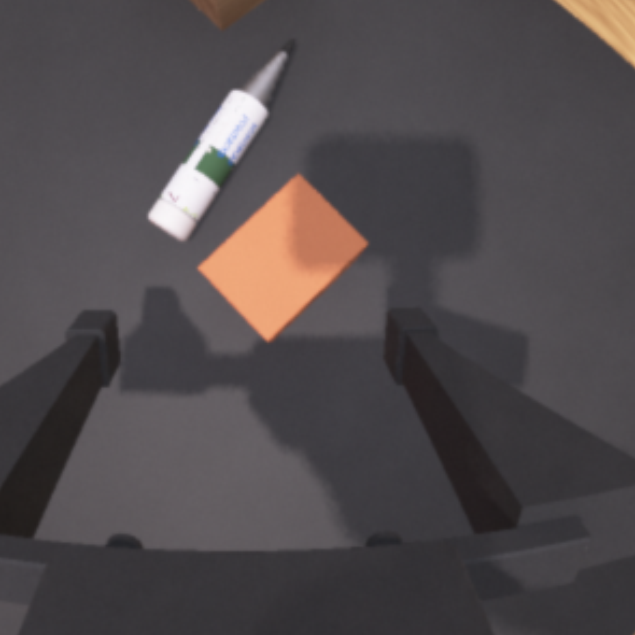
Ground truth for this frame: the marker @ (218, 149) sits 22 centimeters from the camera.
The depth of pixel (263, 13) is 24.3 centimeters.
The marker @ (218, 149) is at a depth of 22 centimeters.
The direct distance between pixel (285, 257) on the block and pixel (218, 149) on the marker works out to 6 centimeters.
